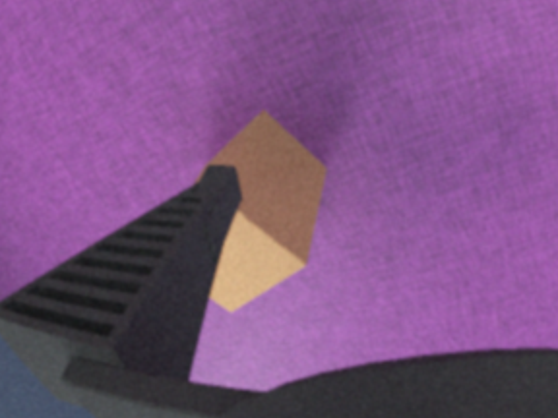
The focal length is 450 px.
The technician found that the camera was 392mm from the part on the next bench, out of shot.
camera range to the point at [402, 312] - 387mm.
